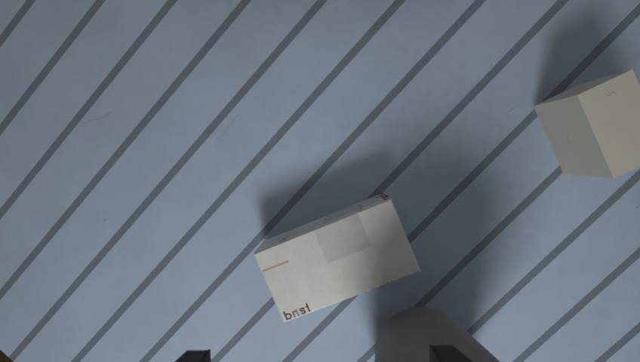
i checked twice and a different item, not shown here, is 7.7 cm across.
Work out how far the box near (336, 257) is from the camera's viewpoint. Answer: About 18.7 cm from the camera.
